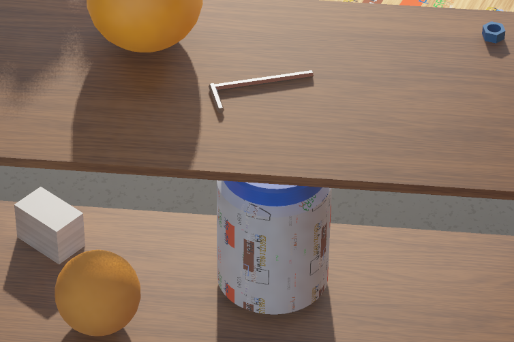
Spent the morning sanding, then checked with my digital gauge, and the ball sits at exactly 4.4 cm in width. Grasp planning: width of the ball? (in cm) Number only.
4.4

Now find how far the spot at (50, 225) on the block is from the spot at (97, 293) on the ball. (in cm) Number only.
7.5

